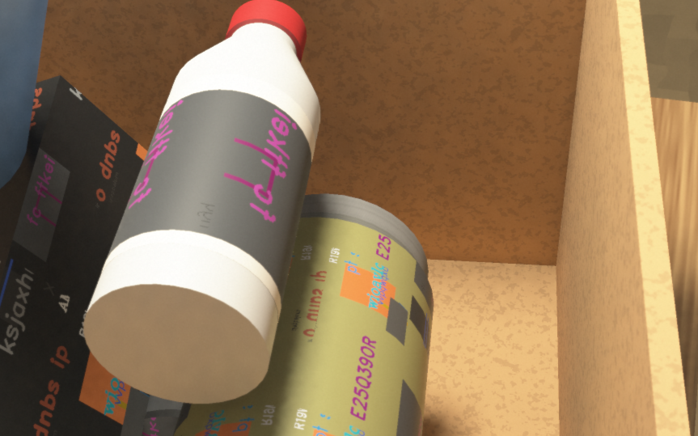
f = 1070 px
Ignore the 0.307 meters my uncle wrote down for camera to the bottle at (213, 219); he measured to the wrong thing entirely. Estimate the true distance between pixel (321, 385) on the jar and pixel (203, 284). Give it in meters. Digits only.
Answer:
0.064
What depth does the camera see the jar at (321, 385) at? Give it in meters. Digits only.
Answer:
0.329
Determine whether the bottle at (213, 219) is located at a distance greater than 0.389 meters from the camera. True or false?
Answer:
False.
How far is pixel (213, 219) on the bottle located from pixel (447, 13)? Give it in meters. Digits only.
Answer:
0.17
